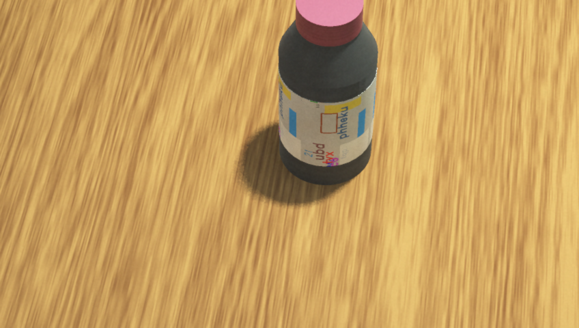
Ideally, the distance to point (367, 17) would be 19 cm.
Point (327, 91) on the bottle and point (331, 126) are 2.5 cm apart.
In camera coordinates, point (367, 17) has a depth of 78.1 cm.
